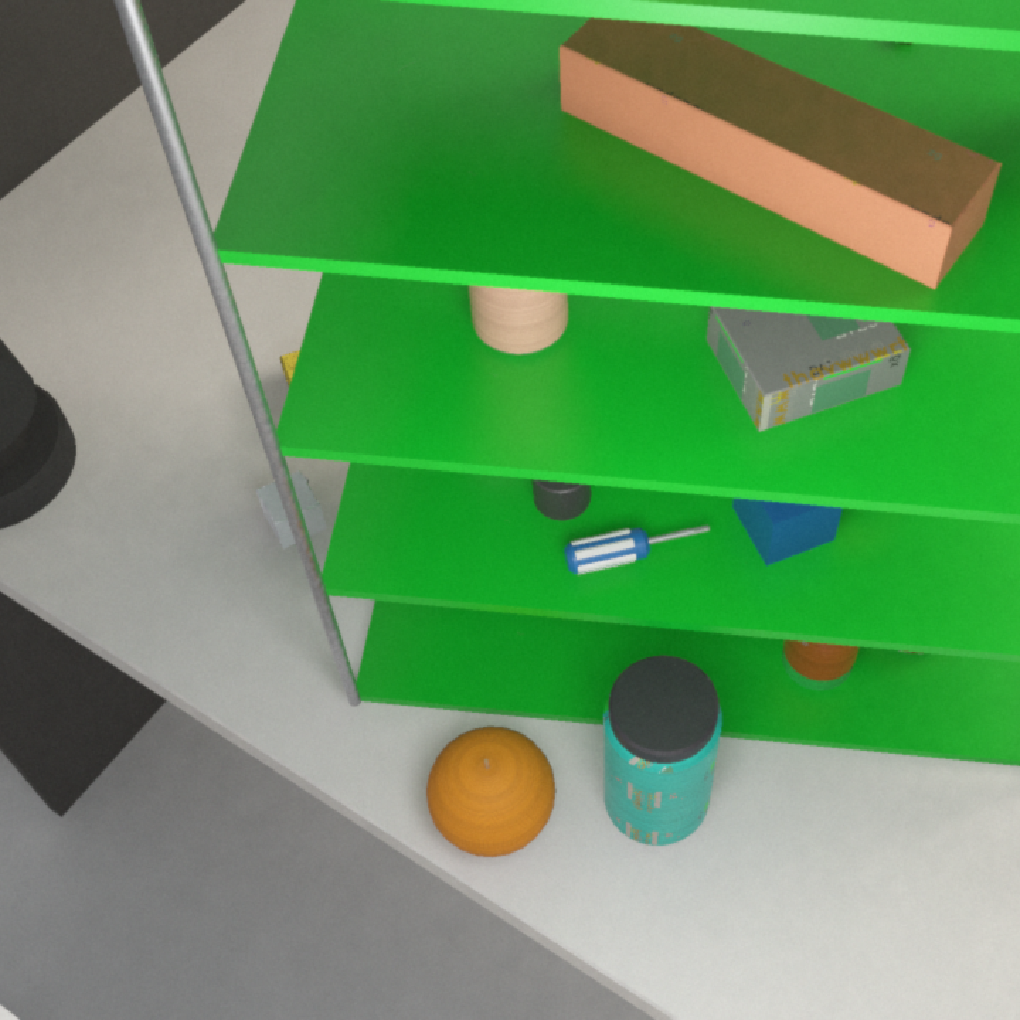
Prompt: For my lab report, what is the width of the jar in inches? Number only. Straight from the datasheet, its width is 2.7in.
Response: 2.7

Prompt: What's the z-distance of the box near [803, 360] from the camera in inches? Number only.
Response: 30.5

